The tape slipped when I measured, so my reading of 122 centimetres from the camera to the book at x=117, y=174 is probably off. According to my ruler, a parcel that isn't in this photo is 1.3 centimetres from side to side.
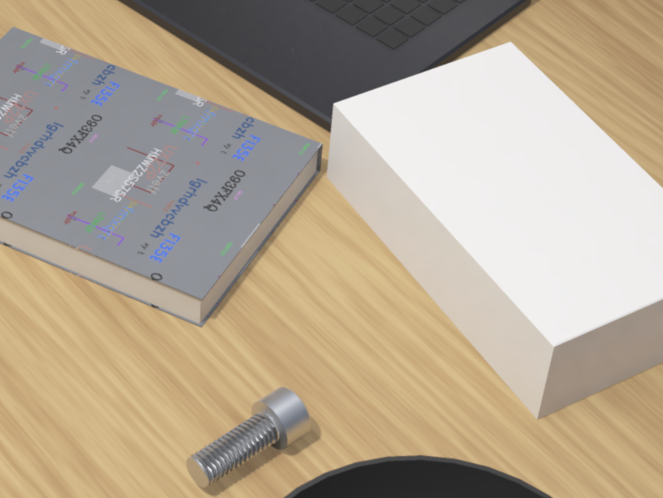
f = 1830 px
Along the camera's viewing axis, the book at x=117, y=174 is 116 centimetres out.
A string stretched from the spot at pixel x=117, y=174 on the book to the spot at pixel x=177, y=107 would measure 8 centimetres.
